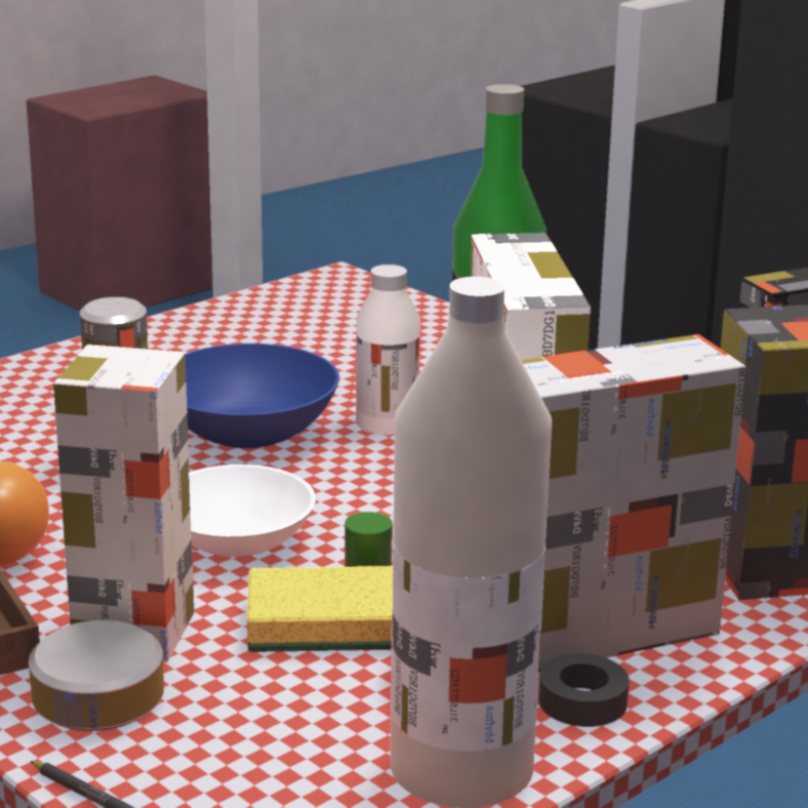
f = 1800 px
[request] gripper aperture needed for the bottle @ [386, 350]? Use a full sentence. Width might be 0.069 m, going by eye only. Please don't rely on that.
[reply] The physical width of the bottle @ [386, 350] comes out to 0.053 m.
